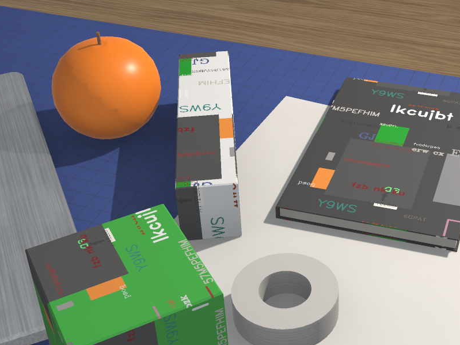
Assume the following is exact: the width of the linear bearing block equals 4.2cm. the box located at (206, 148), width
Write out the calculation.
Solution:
Depth ≈ 59.8 cm
Opposite edges: (176, 147), (235, 143)
Span in pixels = √((235 - 176)² + (147 - 143)²) = 59 px
Focal length ≈ 860 px
Actual span = depth × span in pixels / focal length = 59.8 × 59 / 860 = 4.1 cm
